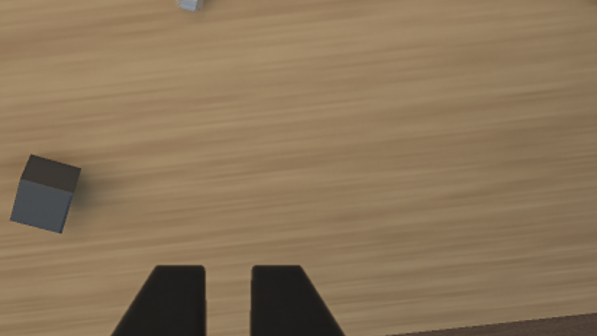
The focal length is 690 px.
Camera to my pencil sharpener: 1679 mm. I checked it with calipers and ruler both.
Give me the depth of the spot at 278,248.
Approx. 306 mm.
